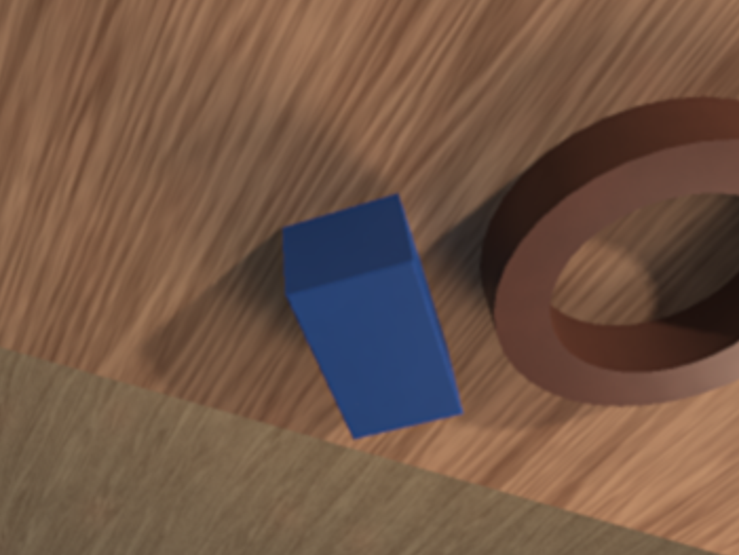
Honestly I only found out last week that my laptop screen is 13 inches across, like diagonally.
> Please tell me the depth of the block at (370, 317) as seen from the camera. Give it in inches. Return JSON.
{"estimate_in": 10.7}
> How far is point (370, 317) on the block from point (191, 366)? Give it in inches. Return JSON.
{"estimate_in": 3.6}
